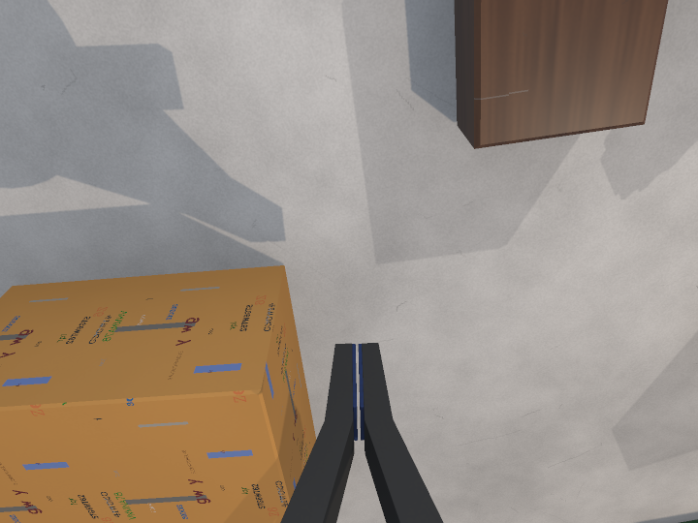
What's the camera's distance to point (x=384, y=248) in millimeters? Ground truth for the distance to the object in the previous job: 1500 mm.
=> 177 mm
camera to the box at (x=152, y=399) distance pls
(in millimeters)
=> 128 mm
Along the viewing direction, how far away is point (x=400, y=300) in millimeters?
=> 191 mm
